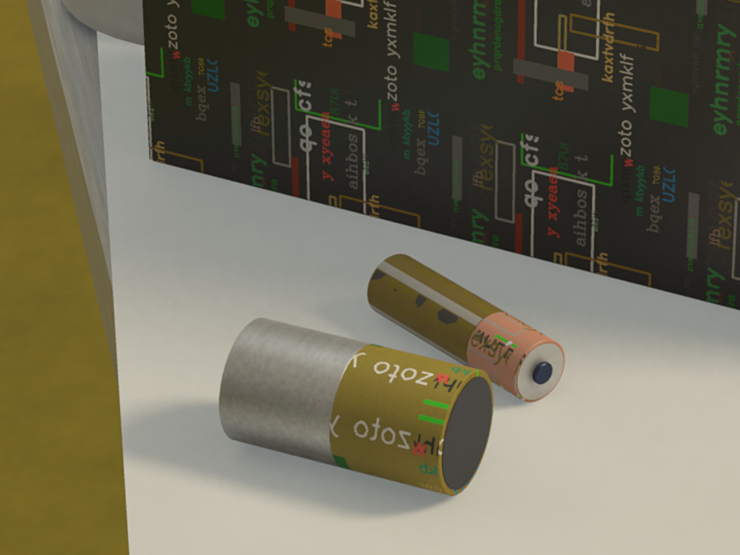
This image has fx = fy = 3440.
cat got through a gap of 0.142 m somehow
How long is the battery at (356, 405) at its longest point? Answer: 0.055 m
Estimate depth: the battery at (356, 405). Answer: 0.684 m
